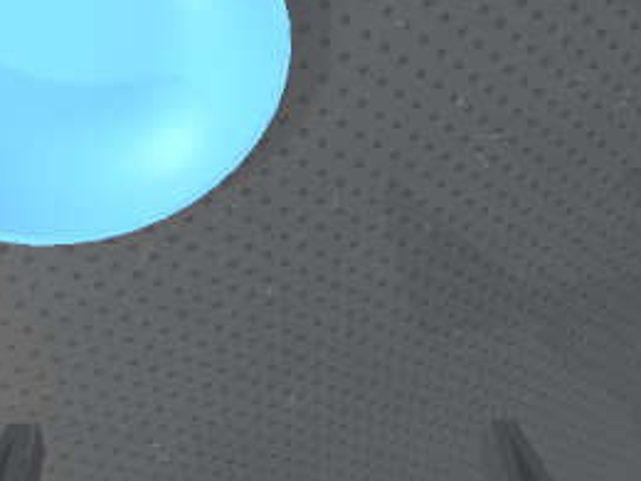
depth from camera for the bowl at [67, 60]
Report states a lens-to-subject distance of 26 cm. 26 cm
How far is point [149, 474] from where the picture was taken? 42.5 cm
